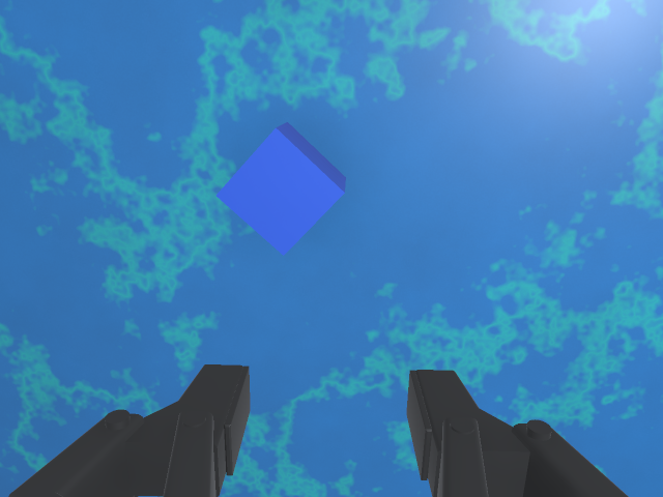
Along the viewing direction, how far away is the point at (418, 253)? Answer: approximately 10.8 inches
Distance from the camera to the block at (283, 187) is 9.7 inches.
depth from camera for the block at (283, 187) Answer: 9.7 inches
